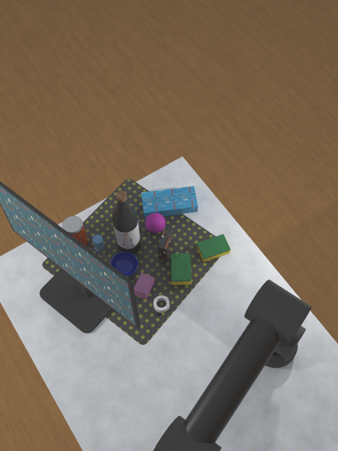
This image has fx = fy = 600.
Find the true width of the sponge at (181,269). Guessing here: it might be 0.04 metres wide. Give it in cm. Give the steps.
Distance ≈ 188.8 cm
Edges: (171, 269), (190, 269)
Apparent size = 190 − 171 = 19 px
Actual size = distance × apparent size / focal length = 188.8 × 19 / 600 = 6.0 cm
